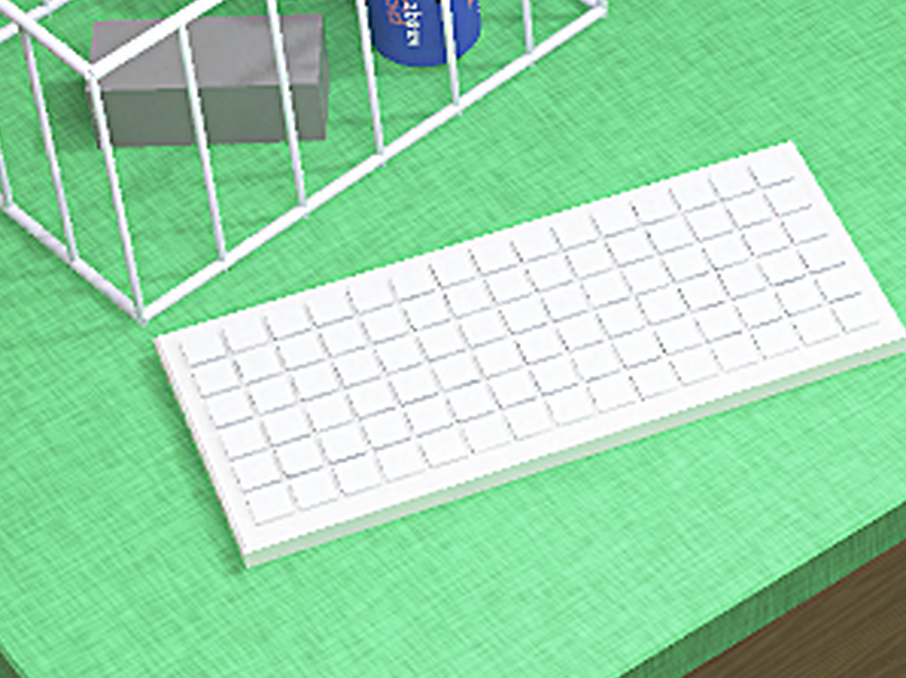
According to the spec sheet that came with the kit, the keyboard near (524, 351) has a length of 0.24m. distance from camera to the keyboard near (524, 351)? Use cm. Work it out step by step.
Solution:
Real span: about 24.0 cm (given)
Edge pixels: (198, 454), (848, 240)
Span in the image = sqrt((848 - 198)^2 + (454 - 240)^2) = 684 px
Focal length: about 3770 px
Distance from the camera = focal length * real span / span in the image = 3770 * 24.0 / 684 = 132.3 cm
